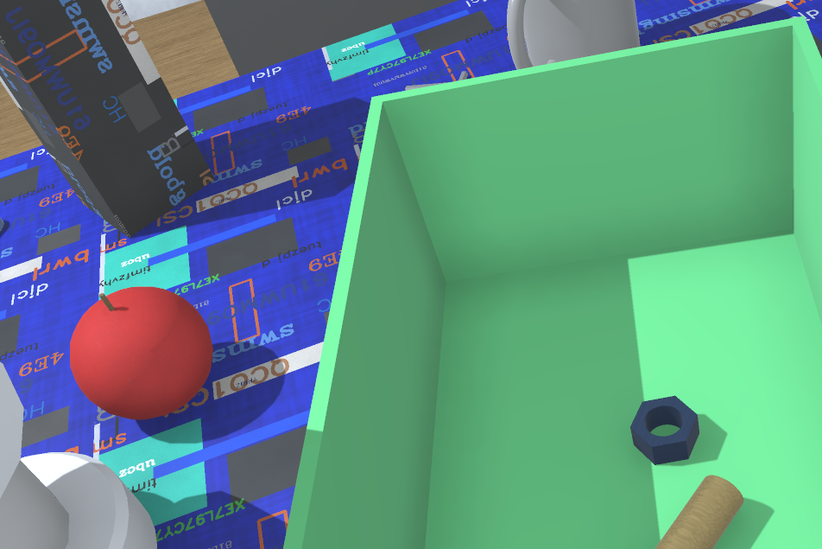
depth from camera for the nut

42.8 centimetres

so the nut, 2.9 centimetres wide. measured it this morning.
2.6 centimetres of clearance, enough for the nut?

no

